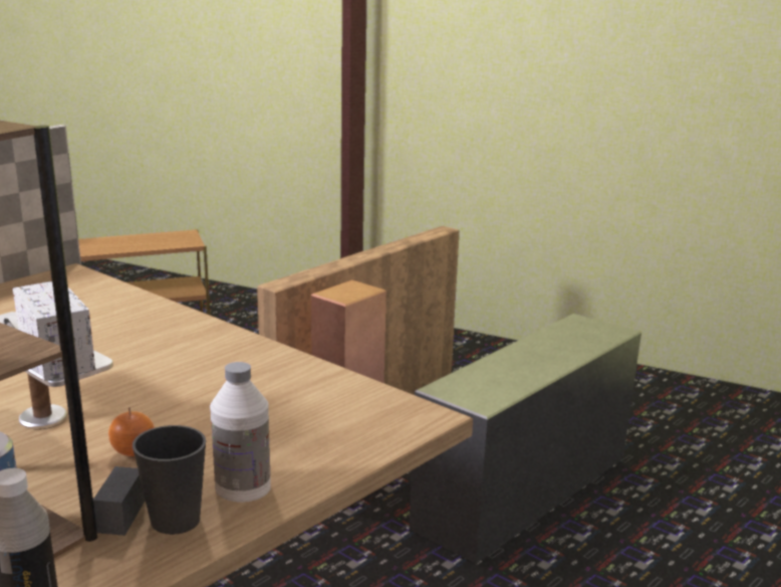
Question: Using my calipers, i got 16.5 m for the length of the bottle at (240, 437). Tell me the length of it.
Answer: 16.5 m can't be right. It looks like about 16.5 centimeters.

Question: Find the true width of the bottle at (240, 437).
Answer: around 6.4 centimeters

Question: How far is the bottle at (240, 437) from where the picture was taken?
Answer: around 104.5 centimeters

